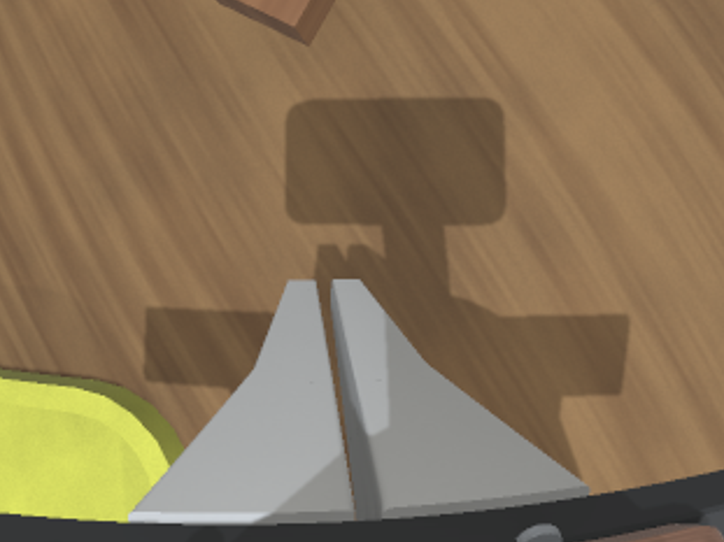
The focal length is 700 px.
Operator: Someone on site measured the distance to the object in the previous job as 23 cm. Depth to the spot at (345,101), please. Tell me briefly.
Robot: The spot at (345,101) is at a depth of 17.9 cm.
